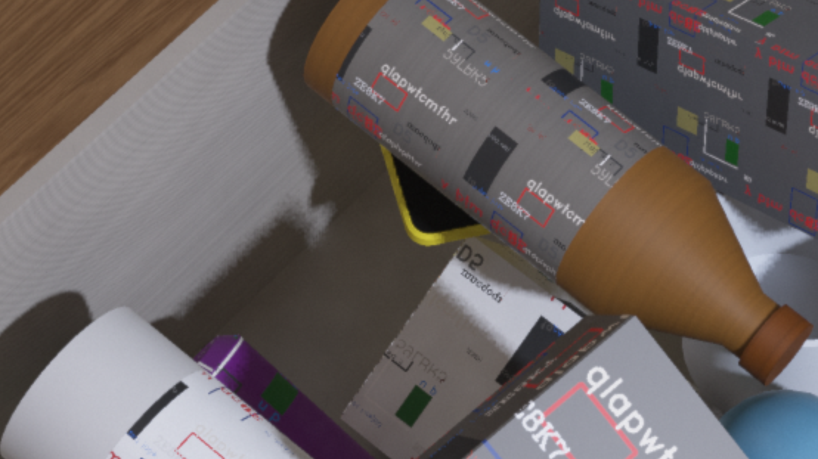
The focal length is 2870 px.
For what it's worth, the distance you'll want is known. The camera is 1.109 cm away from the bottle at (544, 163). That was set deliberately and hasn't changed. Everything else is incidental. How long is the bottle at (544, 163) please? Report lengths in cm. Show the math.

1.109 cm can't be right, so I'll go by the picture.
Distance from the camera ≈ 110.9 cm
Edges: (338, 2), (793, 357)
Span in the image = sqrt((793 - 338)^2 + (357 - 2)^2) = 577 px
Actual span = distance from the camera * span in the image / focal length = 110.9 * 577 / 2870 = 22.3 cm
